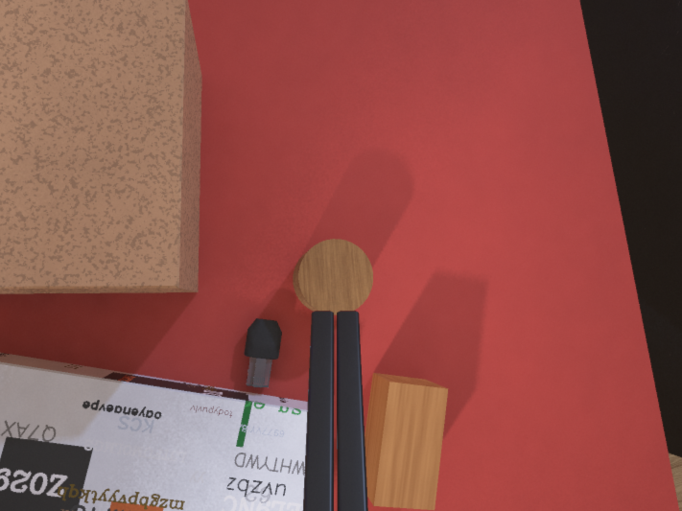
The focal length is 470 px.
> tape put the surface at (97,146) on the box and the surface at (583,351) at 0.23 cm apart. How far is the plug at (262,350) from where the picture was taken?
24.6 cm
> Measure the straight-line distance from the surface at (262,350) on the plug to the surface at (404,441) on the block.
8.6 cm
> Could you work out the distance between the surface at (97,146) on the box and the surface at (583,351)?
Roughly 29.4 cm. The 0.23 cm figure must have the wrong number or unit.
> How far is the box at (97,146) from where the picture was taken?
17.9 cm
